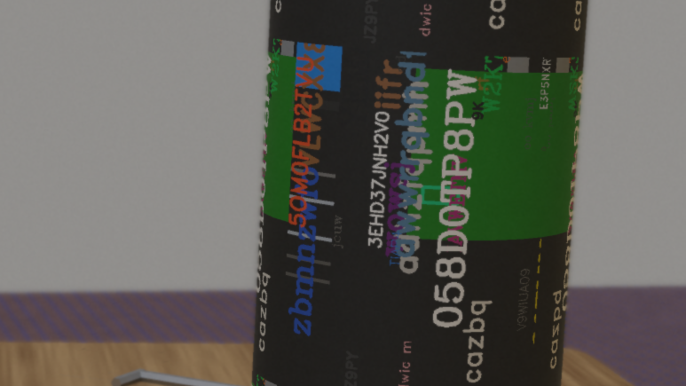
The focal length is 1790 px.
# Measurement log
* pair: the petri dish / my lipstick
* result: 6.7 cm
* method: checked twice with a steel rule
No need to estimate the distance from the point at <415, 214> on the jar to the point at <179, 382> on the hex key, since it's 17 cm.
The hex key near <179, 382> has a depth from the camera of 45.1 cm.
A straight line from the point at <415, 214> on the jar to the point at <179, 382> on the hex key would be 17 cm long.
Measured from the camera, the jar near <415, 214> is 29.5 cm away.
